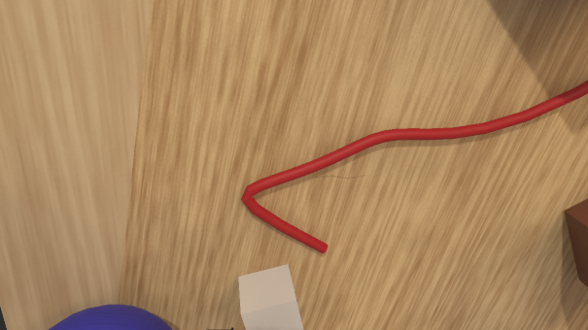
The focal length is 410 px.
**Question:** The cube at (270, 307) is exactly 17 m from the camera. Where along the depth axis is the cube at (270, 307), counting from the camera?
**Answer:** I think there's been a mix-up: it looks like 17.2 cm, not 17 m.

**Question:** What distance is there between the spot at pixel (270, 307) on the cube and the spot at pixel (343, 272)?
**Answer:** approx. 4.6 cm

